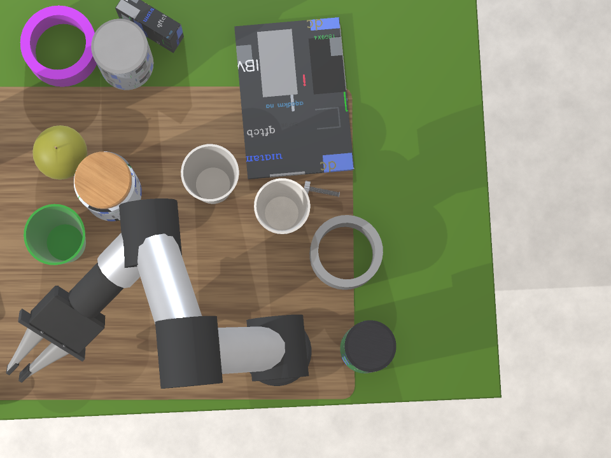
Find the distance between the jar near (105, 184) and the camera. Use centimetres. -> 185cm
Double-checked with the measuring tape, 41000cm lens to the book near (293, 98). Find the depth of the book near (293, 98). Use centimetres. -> It looks closer to 198cm, so I'd double-check that 41000cm.
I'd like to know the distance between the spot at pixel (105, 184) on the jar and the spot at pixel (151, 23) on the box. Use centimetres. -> 24cm
